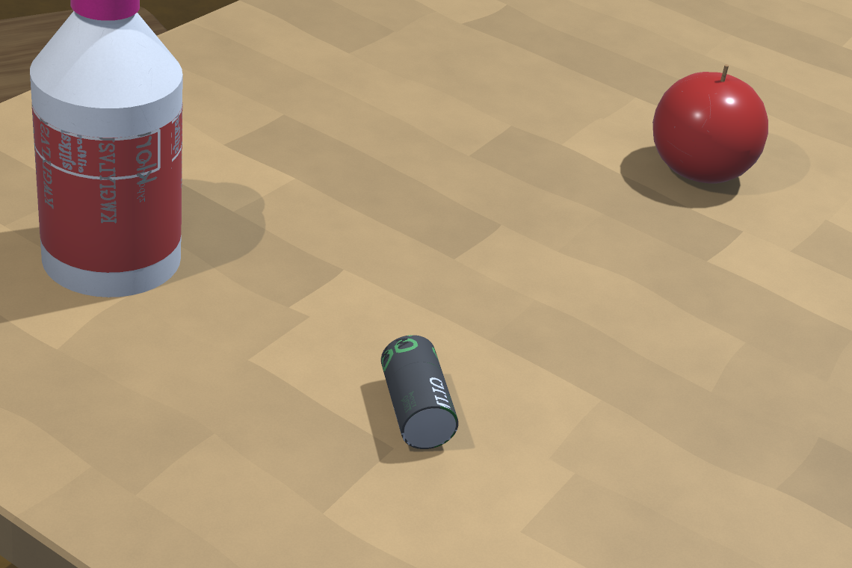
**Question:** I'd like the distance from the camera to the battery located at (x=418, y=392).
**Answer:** Around 624 millimetres.

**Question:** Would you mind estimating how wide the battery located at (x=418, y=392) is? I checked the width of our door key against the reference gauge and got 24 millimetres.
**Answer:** 25 millimetres or so.

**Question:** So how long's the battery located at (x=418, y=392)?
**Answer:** Maybe 55 millimetres.

